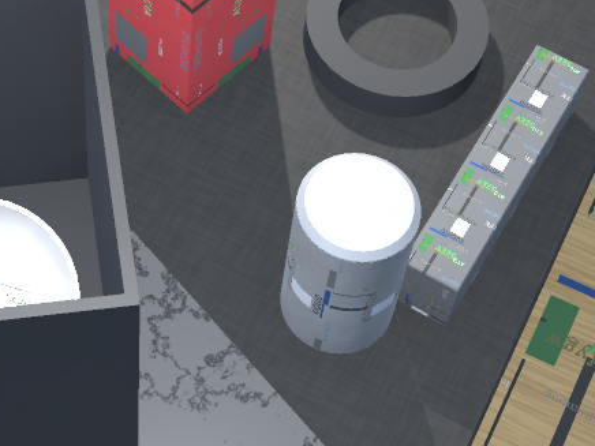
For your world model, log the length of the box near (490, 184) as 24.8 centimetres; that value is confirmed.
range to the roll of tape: 144.5 centimetres
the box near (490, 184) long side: 24.8 centimetres
